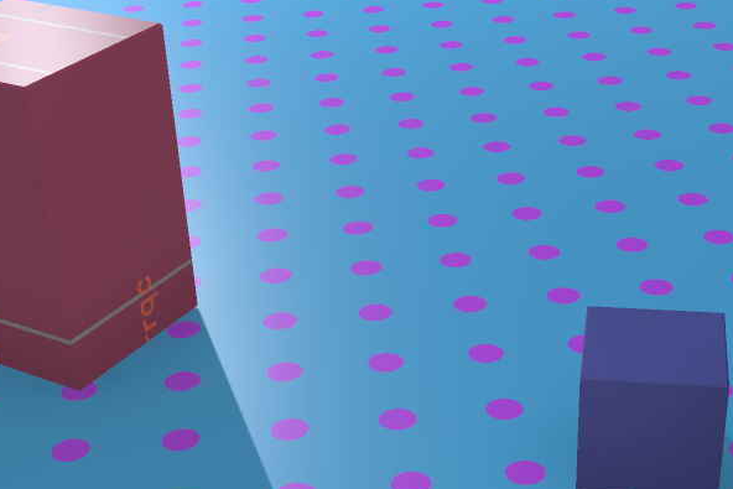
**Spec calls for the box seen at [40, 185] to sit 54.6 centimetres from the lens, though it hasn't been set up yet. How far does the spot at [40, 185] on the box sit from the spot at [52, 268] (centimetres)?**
3.2

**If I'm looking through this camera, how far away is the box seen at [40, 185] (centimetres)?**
47.2

